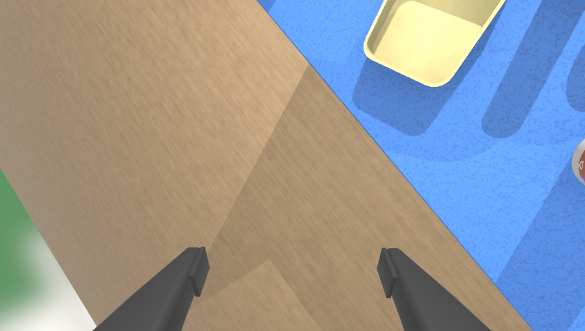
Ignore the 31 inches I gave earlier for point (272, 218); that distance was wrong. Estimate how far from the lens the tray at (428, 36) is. roughly 10.7 inches
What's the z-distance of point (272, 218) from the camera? roughly 51.2 inches
